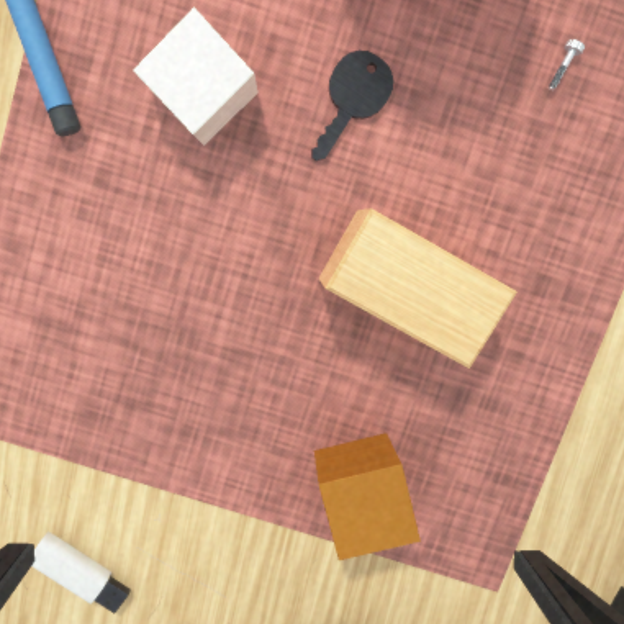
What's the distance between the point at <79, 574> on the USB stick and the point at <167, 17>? 24.7 cm.
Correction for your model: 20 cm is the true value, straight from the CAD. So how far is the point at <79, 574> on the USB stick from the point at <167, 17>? 20 cm.
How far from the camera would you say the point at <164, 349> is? 20.1 cm.
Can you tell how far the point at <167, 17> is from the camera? 18.3 cm.
